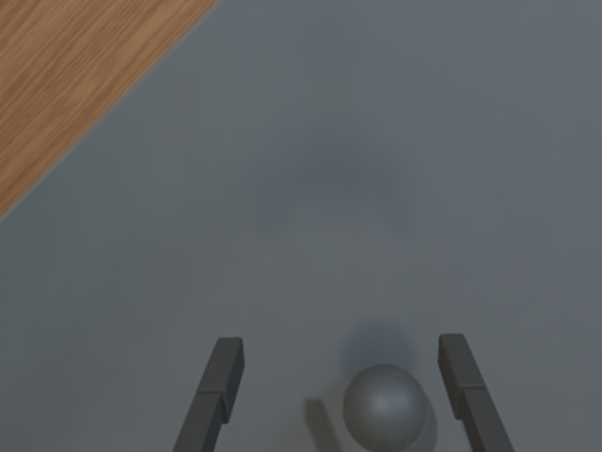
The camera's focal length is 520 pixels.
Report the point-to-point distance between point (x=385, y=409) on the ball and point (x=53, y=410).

Close to 6.7 in.

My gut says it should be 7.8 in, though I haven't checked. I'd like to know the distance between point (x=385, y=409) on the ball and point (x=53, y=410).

They're about 6.7 in apart.

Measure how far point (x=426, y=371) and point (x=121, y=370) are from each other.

That's roughly 5.9 in.

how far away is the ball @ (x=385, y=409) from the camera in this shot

About 8.7 in.

